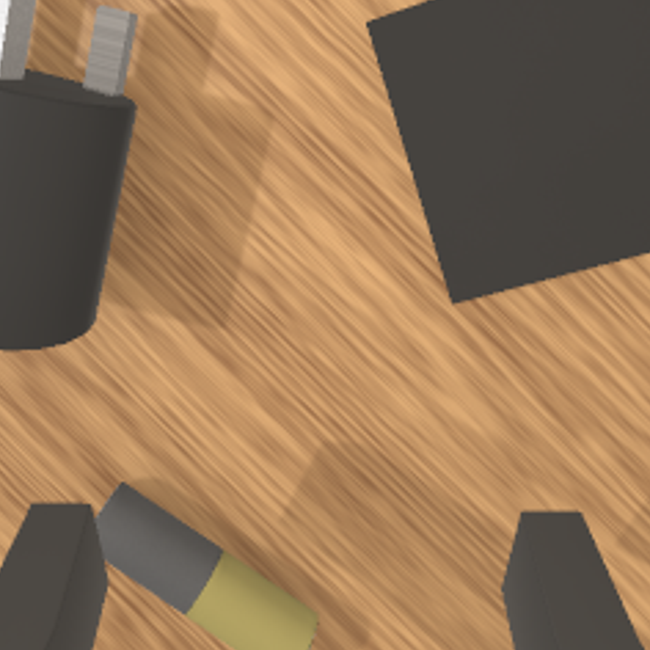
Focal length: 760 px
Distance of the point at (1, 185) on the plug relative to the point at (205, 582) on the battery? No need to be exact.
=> 0.09 metres
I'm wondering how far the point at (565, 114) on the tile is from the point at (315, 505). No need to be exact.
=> 0.09 metres
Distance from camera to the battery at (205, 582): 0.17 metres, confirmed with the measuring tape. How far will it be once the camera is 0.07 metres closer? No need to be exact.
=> 0.1 metres
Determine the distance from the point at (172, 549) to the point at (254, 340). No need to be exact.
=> 0.05 metres
